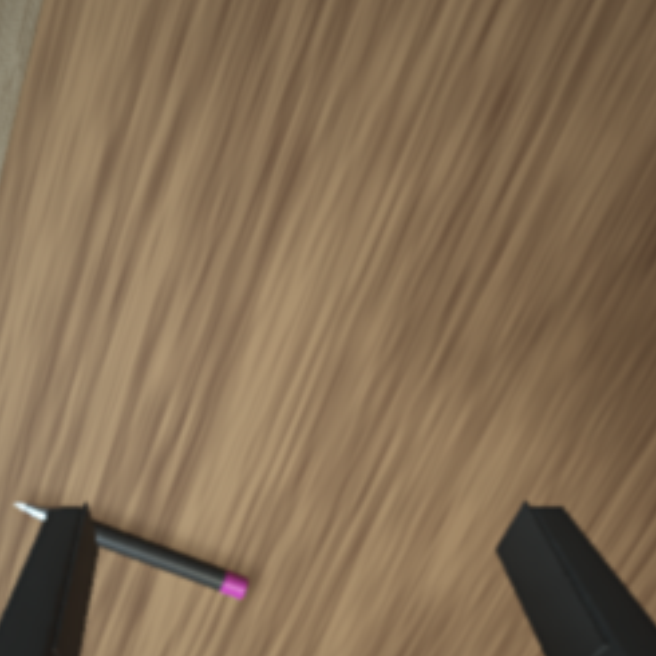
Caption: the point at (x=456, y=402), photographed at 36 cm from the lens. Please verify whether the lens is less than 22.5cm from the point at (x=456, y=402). Nope
